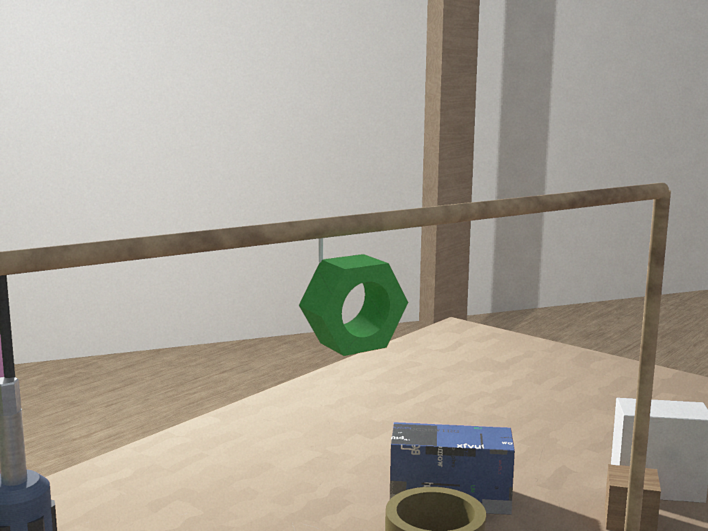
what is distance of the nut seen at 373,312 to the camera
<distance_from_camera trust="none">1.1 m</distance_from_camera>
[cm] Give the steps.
Actual span ≈ 3.6 cm
Edges: (309, 282), (397, 324)
Span in pixels = sqrt((397 - 309)^2 + (324 - 282)^2) = 98 px
Focal length ≈ 910 px
Depth = focal length * actual span / span in pixels = 910 * 3.6 / 98 = 33.4 cm
